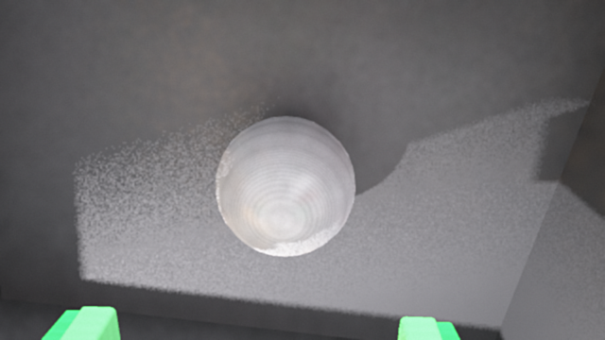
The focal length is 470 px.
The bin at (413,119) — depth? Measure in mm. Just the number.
159
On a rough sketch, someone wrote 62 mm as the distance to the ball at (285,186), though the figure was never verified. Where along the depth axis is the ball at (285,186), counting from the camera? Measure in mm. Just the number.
125
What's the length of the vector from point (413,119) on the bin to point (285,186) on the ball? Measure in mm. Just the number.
58
